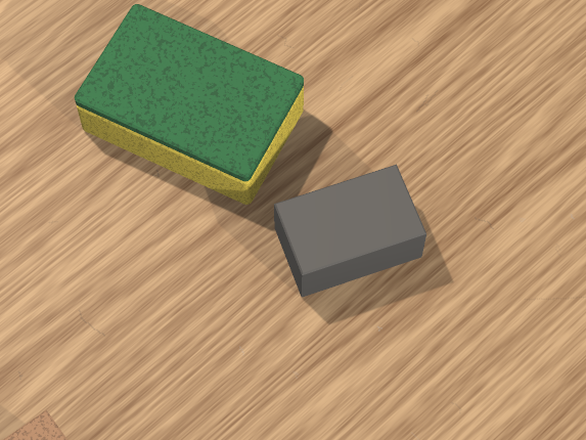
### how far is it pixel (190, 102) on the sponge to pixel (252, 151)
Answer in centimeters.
3.7 centimetres

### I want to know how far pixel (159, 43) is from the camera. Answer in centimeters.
67.9 centimetres

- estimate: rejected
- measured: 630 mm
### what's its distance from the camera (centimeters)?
63 centimetres

